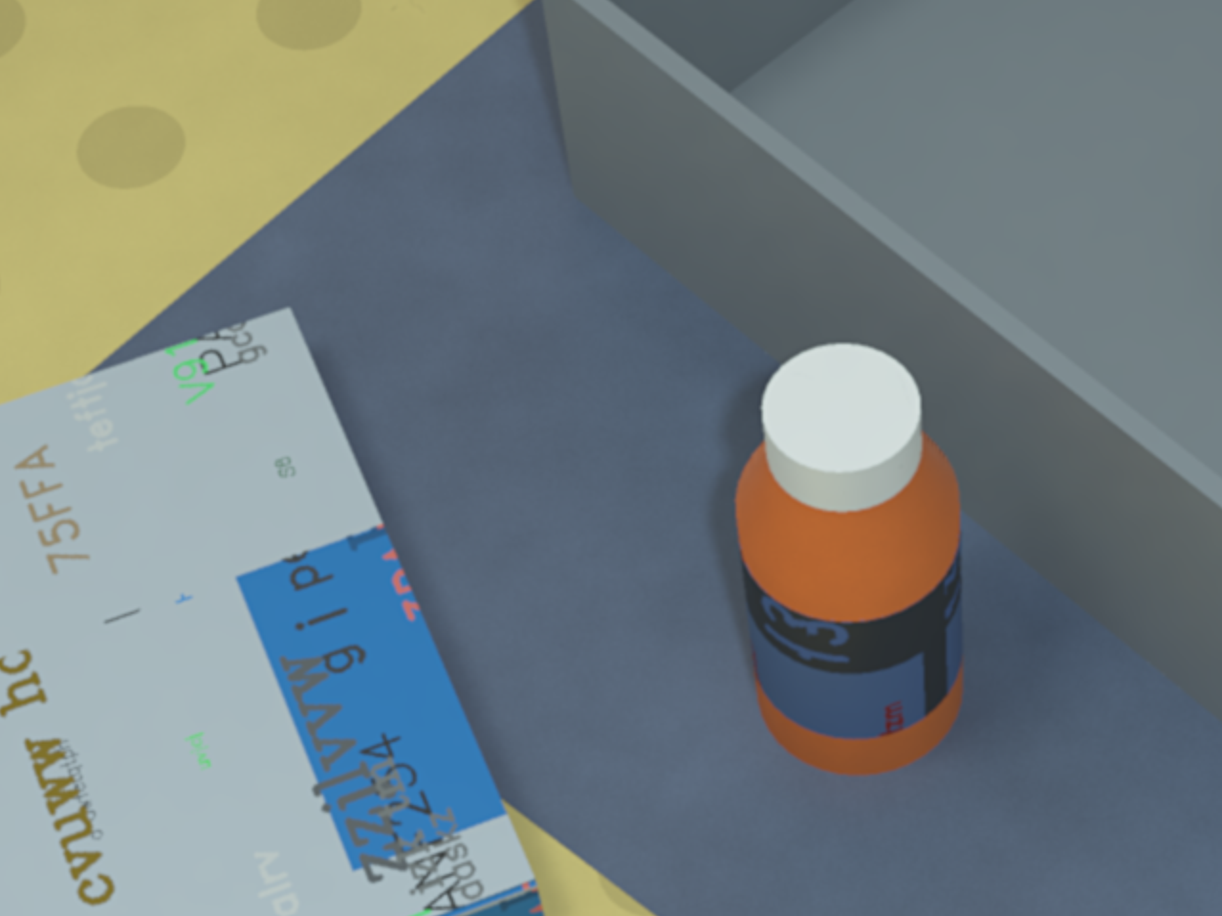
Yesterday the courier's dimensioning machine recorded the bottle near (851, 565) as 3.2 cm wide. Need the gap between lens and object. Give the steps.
Actual size = 3.2 cm (as stated)
Opposite edges: (742, 564), (960, 556)
Apparent size = sqrt((960 - 742)^2 + (564 - 556)^2) = 218 px
Focal length ≈ 3580 px
Distance from the camera = focal length * actual size / apparent size = 3580 * 3.2 / 218 = 52.6 cm
